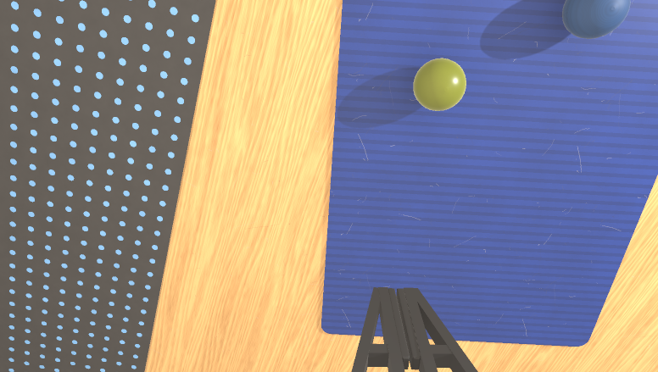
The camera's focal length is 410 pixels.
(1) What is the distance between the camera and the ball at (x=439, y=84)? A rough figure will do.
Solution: 31 cm
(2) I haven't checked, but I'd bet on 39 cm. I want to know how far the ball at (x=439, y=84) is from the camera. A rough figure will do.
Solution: 31 cm
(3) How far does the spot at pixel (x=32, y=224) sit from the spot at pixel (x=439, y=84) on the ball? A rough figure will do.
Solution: 153 cm
